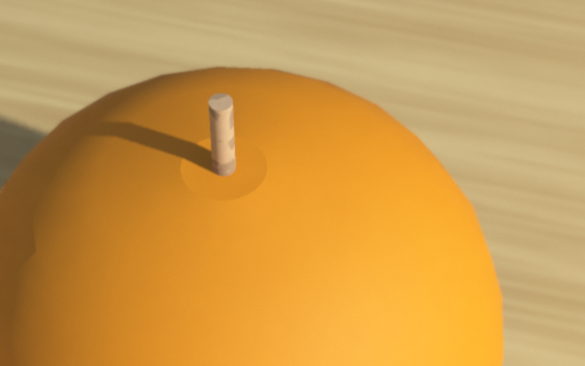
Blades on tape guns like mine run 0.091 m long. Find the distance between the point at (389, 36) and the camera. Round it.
0.28 m.

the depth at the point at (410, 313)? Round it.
0.18 m.

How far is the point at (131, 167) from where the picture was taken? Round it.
0.19 m.

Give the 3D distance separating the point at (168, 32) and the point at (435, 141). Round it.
0.05 m.

